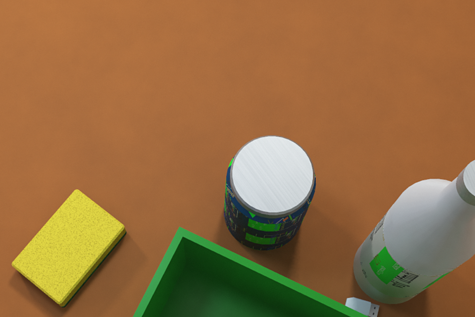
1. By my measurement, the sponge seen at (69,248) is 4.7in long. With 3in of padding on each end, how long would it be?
10.7in.
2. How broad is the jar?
3.6in.
